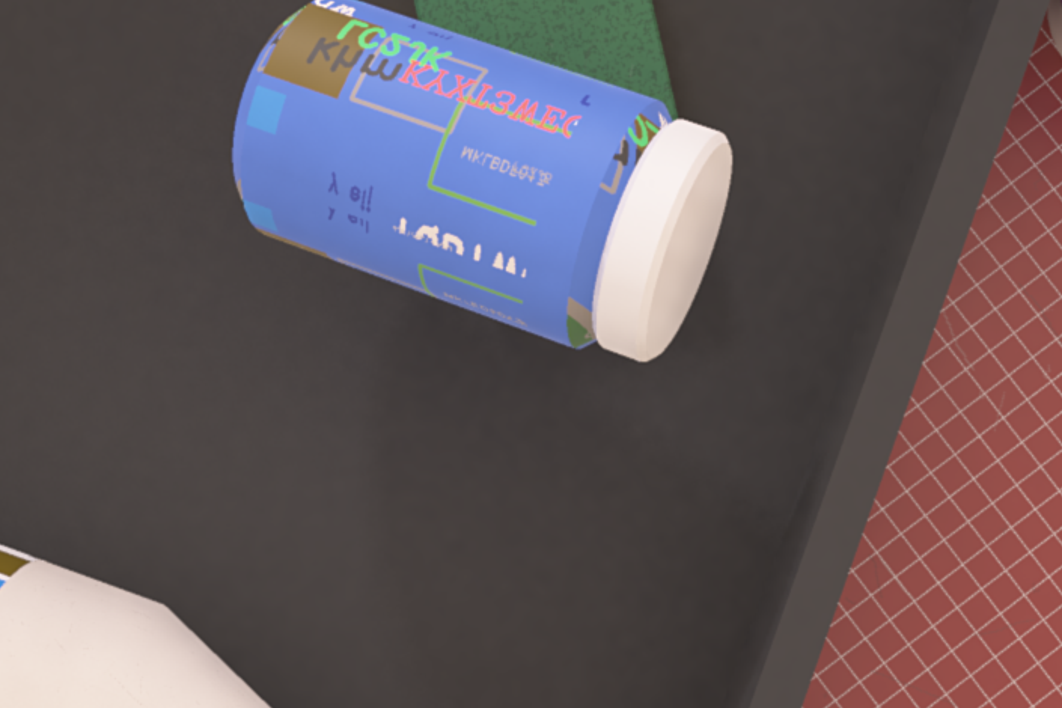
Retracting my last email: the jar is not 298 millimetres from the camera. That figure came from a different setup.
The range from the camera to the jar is 426 millimetres.
